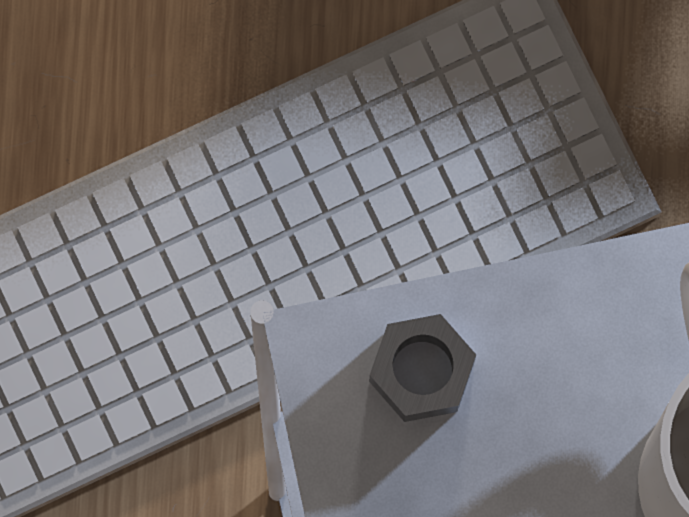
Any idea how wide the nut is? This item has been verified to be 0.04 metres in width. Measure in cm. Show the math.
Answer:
Physical size: about 4.0 cm (given)
There's nothing to calculate: the width is 4.0 cm.
